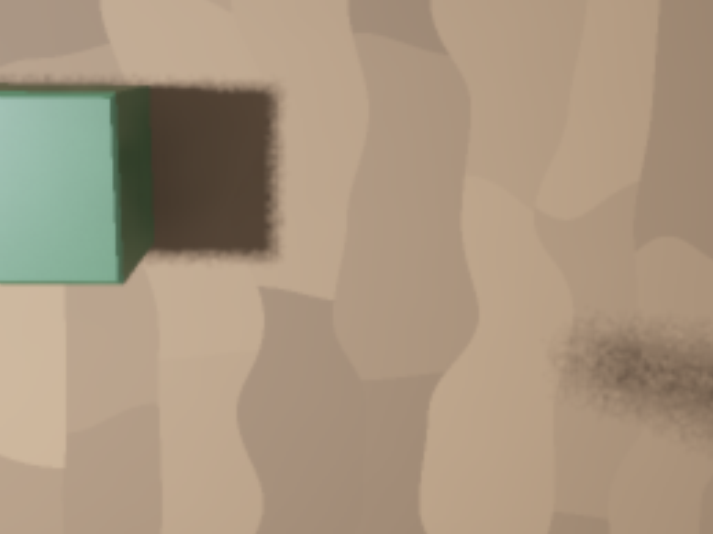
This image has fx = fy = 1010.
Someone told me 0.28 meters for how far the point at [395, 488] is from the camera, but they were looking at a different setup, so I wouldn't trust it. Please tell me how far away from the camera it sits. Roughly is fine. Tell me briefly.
I'd estimate 0.29 meters.

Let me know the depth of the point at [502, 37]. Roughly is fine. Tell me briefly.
It's about 0.27 meters away.

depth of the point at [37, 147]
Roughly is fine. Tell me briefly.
It's 0.21 meters away.

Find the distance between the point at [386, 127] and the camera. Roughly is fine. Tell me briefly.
Looks like 0.27 meters.

